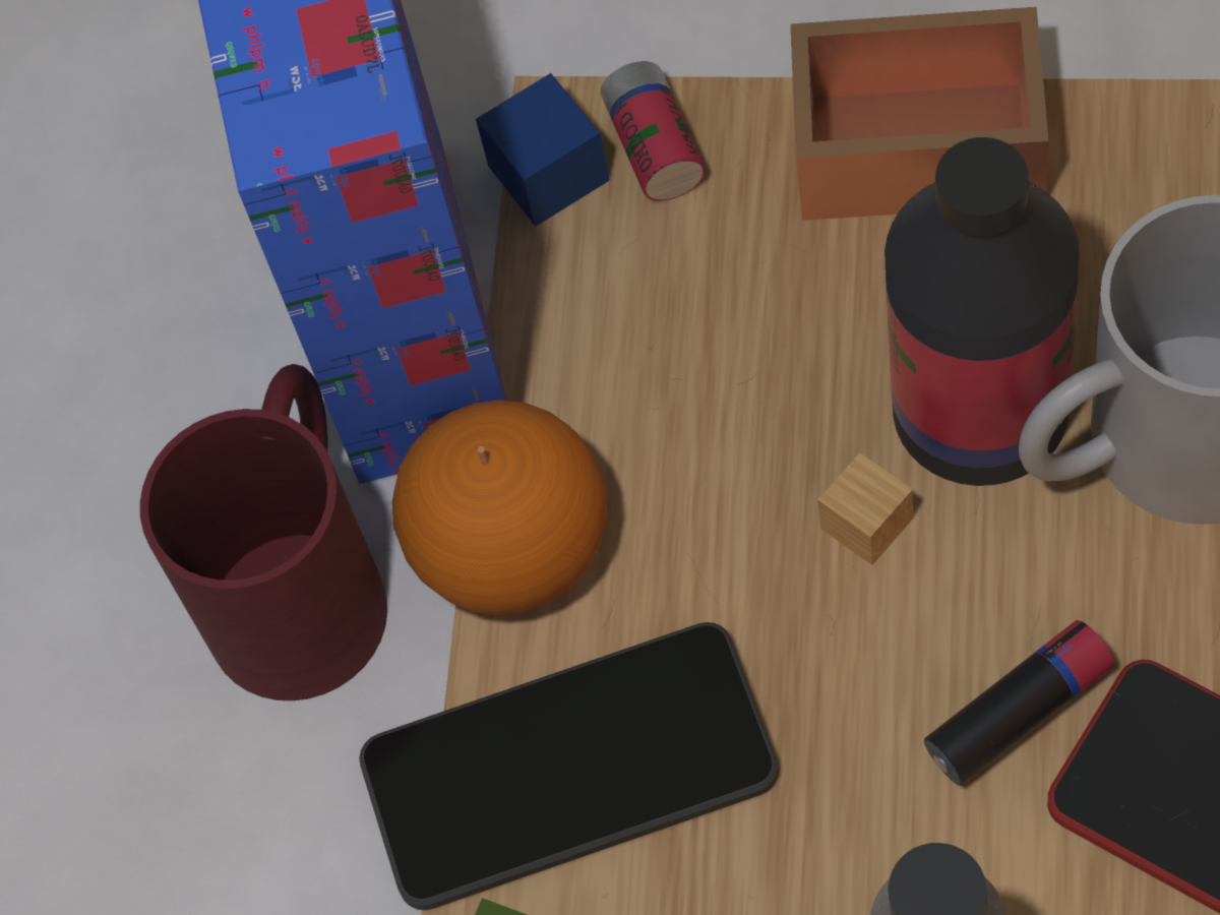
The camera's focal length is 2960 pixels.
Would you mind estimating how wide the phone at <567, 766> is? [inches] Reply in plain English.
The phone at <567, 766> has a width of 2.7 inches.
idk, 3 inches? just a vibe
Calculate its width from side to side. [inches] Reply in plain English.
The phone at <567, 766> has a width of 2.7 inches.
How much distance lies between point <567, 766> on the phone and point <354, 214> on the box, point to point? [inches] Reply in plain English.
The vector from point <567, 766> on the phone to point <354, 214> on the box has a length of 8.6 inches.
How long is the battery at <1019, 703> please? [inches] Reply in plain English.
The overall length of the battery at <1019, 703> works out to 2.9 inches.
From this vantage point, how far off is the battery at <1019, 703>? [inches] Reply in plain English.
In camera coordinates, the battery at <1019, 703> has a depth of 40.5 inches.
